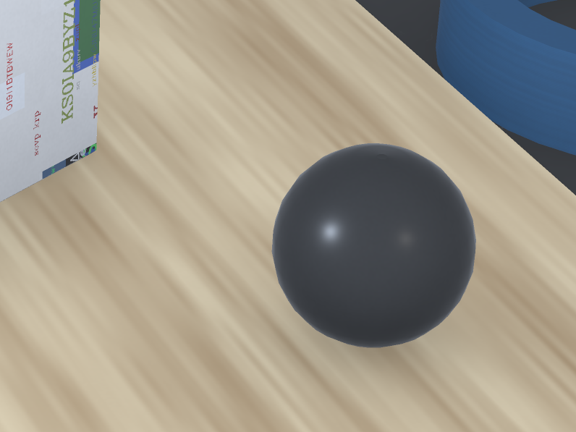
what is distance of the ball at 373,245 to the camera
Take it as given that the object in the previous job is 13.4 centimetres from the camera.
44.7 centimetres
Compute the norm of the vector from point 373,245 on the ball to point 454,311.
4.1 centimetres
